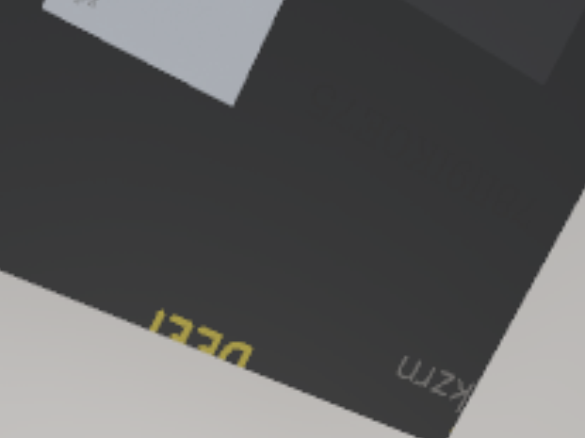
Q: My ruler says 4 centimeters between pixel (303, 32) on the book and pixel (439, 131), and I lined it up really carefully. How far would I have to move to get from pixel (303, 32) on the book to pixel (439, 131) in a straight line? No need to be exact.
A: 4 centimeters
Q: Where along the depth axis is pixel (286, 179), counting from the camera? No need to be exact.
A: 18 centimeters
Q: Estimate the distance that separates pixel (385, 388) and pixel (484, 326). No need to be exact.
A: 3 centimeters
